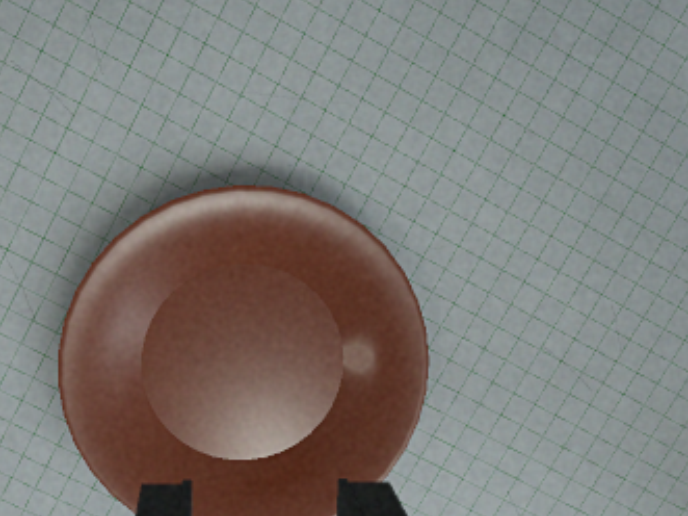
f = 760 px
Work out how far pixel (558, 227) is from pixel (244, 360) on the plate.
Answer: 17 cm
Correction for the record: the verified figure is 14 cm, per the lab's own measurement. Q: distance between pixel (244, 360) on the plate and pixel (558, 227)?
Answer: 14 cm
